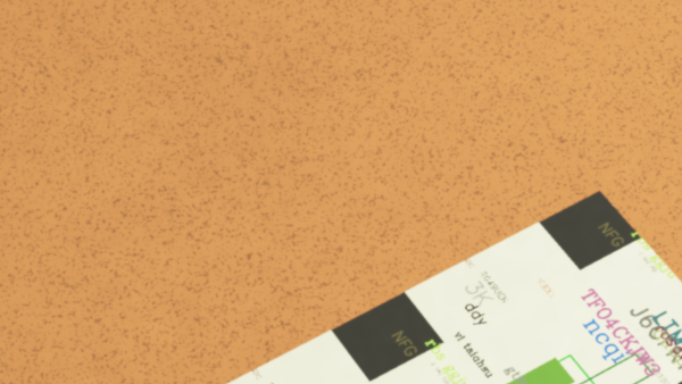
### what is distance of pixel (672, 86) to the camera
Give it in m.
0.86 m

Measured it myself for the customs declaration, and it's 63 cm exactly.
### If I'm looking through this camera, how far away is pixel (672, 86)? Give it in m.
0.63 m

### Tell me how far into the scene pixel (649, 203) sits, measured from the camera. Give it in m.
0.605 m

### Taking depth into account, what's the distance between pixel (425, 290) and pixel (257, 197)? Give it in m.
0.053 m

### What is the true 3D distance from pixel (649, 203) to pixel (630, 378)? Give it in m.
0.054 m

